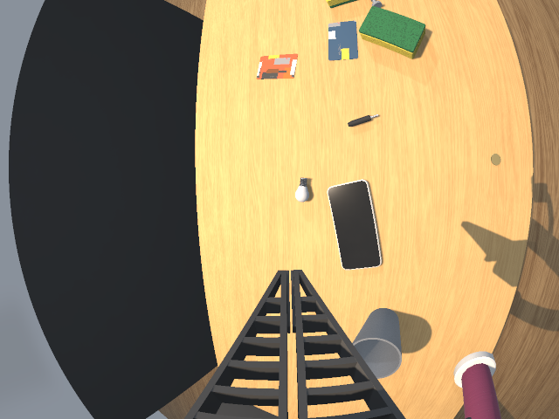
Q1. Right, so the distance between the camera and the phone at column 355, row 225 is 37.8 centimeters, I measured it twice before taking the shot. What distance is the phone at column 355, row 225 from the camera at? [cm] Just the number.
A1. 37.8

